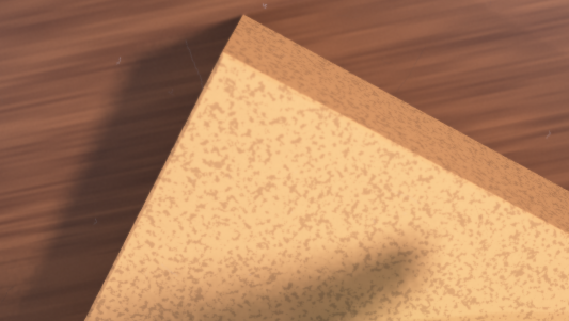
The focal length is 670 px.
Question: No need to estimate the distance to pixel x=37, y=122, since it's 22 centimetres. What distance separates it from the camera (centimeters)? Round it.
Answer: 22

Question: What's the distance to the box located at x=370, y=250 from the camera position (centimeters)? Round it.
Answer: 18

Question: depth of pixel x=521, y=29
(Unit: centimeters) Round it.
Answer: 20

